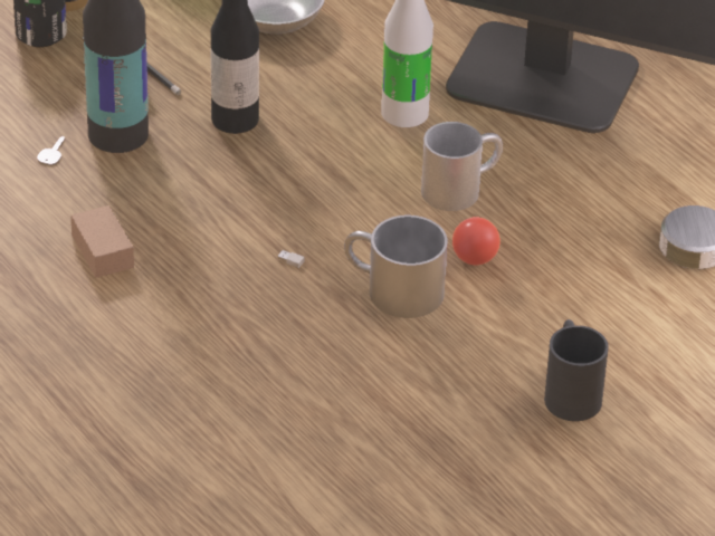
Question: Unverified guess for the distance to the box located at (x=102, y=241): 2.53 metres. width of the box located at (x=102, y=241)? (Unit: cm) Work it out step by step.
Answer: Distance from the camera ~ 349.2 cm
Edges: (81, 252), (122, 230)
Span in the image = sqrt((122 - 81)**2 + (252 - 230)**2) = 47 px
Focal length ~ 2950 px
Real span = distance from the camera * span in the image / focal length = 349.2 * 47 / 2950 = 5.6 cm
